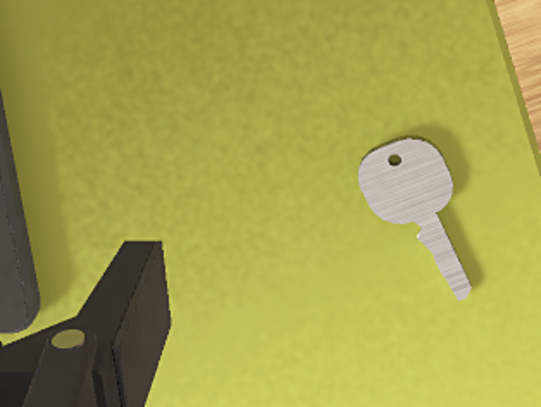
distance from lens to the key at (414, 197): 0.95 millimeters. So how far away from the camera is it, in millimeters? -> Roughly 273 millimeters. The 0.95 millimeters figure must have the wrong number or unit.
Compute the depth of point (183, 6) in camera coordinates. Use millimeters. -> Close to 259 millimeters.
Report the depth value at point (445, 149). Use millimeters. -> About 268 millimeters.
